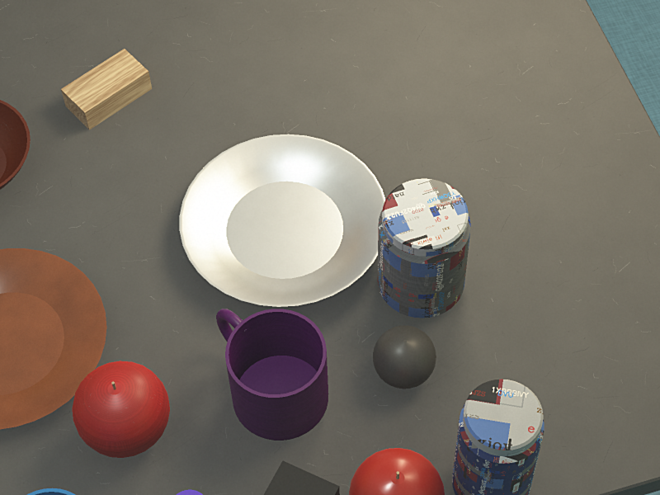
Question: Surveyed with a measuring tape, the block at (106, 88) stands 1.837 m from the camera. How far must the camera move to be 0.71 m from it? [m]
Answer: 1.127

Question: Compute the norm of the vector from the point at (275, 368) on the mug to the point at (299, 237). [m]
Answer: 0.181

